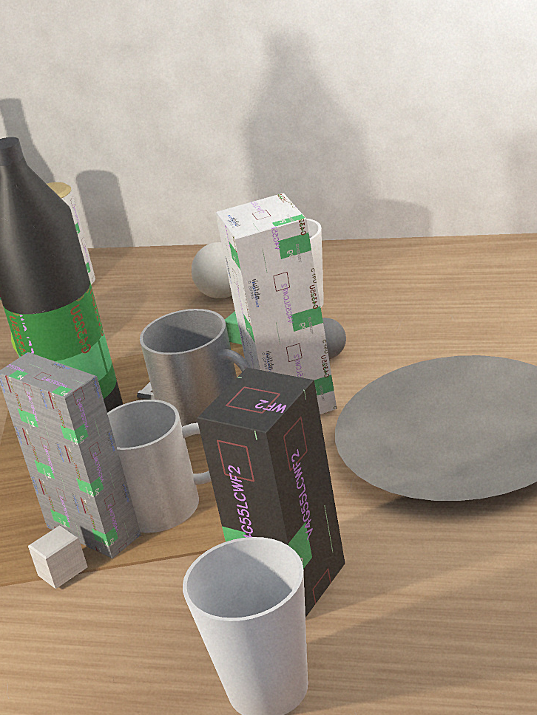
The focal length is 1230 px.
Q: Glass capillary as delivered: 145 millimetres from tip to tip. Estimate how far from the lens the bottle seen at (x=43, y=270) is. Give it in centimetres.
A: approximately 114.9cm
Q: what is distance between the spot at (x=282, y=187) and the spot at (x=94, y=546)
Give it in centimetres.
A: approximately 60.6cm
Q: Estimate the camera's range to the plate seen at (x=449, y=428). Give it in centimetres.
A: approximately 116.8cm
